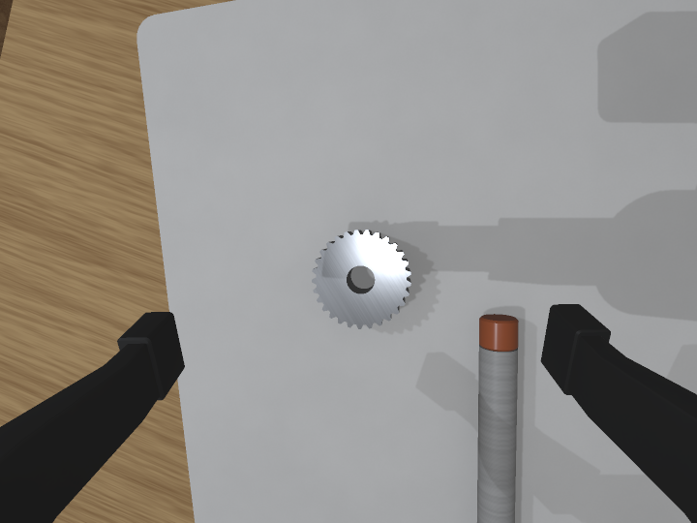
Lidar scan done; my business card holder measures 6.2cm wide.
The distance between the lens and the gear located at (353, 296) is 19cm.
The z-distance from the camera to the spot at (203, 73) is 21cm.
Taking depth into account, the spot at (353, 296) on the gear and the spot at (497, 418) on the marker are 9cm apart.
